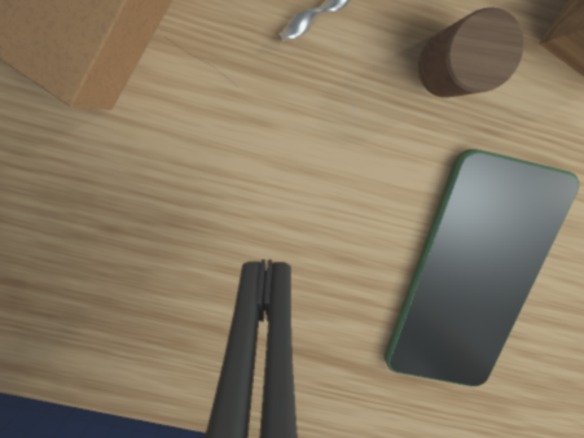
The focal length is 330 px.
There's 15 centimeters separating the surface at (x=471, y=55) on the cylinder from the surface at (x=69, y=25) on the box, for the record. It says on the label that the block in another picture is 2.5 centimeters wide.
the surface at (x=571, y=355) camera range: 20.1 centimeters
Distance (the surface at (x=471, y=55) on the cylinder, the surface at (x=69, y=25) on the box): 15 centimeters
